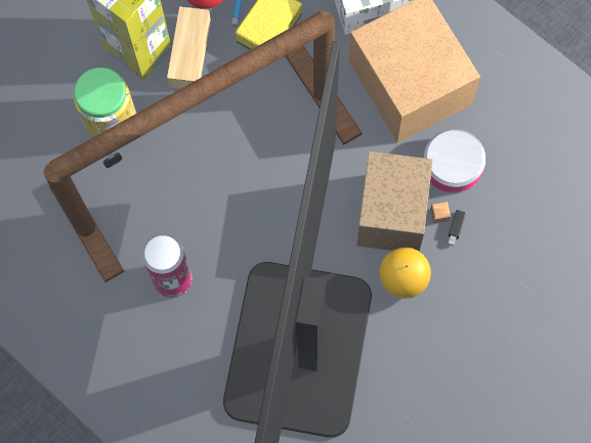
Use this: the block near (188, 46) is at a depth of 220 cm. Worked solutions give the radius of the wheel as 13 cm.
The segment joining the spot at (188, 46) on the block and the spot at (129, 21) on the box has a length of 19 cm.
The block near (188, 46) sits 220 cm from the camera.
